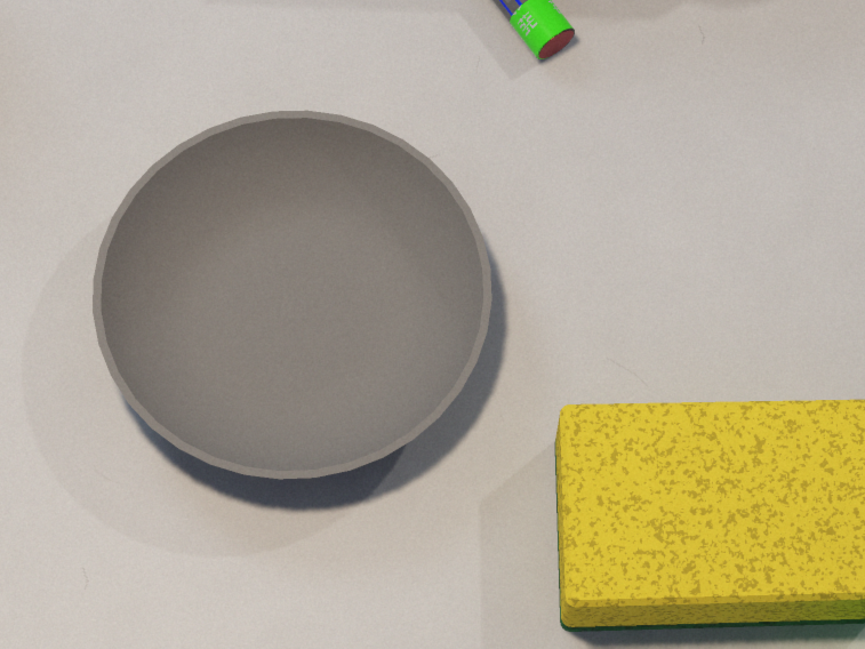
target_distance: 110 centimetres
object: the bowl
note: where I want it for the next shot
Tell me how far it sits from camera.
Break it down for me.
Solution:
True span ≈ 14.2 cm
Opposite edges: (93, 294), (490, 294)
Span in pixels = 490 − 93 = 397 px
Focal length ≈ 2890 px
Depth = focal length × true span ÷ span in pixels = 2890 × 14.2 ÷ 397 = 103.4 cm
